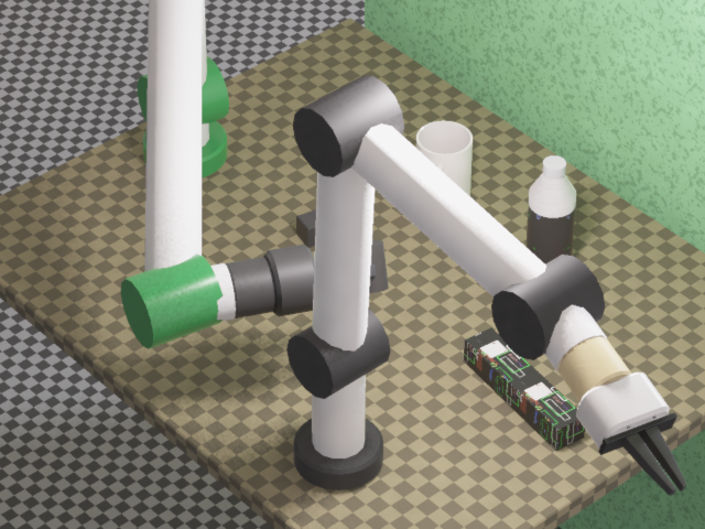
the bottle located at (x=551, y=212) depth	3.66 meters.
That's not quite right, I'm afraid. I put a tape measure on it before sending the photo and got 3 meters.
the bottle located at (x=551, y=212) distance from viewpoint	3 meters.
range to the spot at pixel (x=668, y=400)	2.91 meters.
